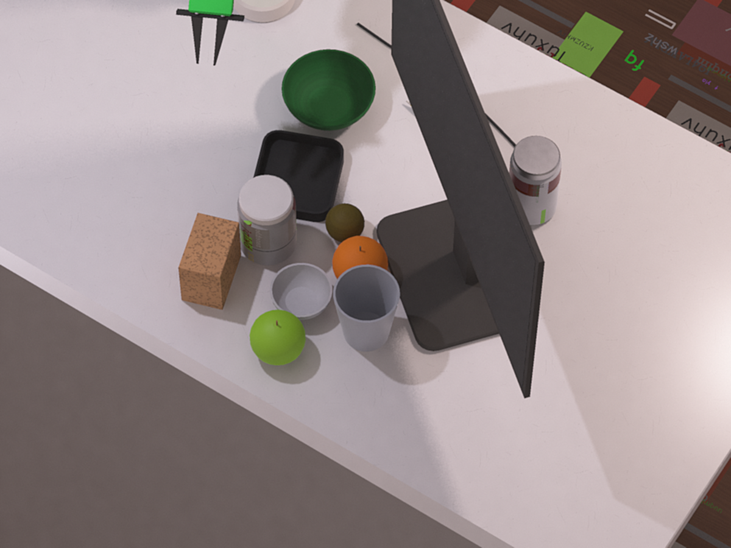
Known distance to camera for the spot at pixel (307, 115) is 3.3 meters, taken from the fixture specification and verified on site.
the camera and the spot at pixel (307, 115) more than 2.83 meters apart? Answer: Yes.
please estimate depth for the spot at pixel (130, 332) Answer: Approximately 2.74 meters.
